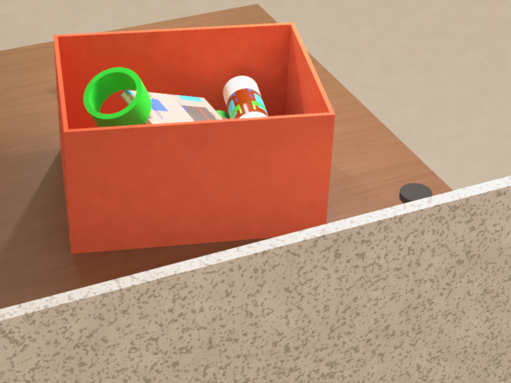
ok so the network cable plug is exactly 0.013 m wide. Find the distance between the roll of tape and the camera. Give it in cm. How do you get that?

True size ≈ 9.9 cm
Edge pixels: (83, 99), (148, 94)
Apparent size = √((148 − 83)² + (99 − 94)²) = 65 px
Focal length ≈ 1260 px
Depth = focal length × true size ÷ apparent size = 1260 × 9.9 ÷ 65 = 191.9 cm
